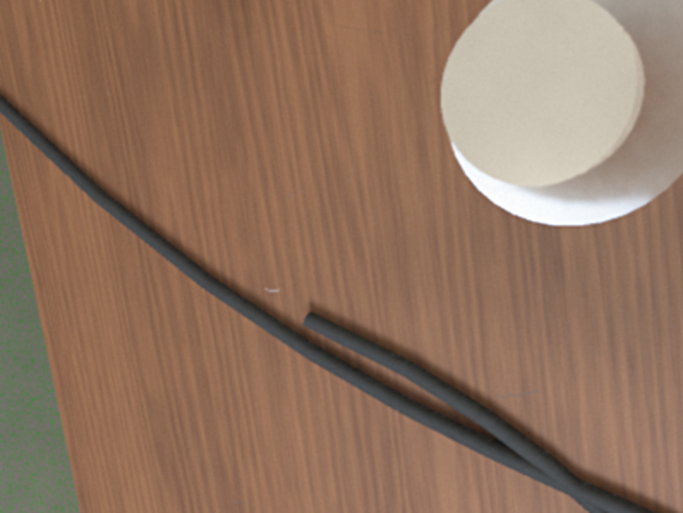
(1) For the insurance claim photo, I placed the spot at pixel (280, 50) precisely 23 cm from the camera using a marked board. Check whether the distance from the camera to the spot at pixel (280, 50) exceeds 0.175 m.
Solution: yep
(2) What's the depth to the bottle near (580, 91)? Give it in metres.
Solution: 0.095
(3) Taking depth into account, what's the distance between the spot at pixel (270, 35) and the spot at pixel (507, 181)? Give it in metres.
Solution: 0.151
